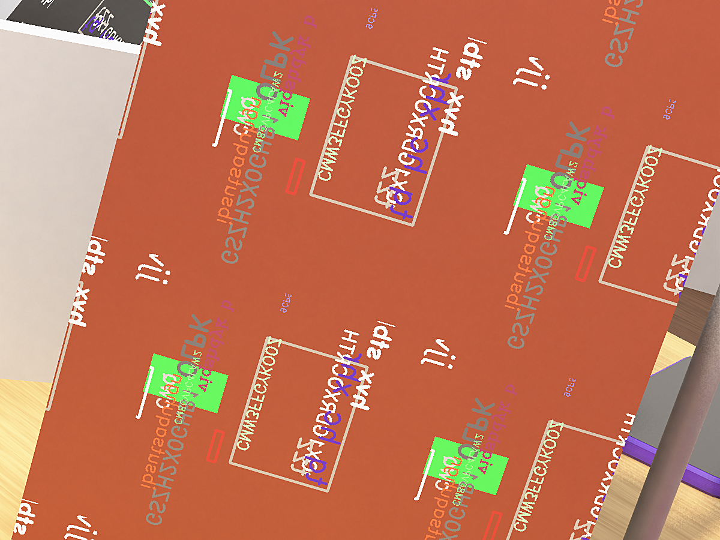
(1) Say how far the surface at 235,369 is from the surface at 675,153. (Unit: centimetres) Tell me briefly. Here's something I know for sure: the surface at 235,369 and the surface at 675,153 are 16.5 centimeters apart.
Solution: Straight line: 16.5 centimeters.
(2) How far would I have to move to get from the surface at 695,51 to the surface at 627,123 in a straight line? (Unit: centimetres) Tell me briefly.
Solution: It comes to 3.1 centimeters.
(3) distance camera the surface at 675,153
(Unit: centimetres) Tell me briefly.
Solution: 58 centimeters from the camera.
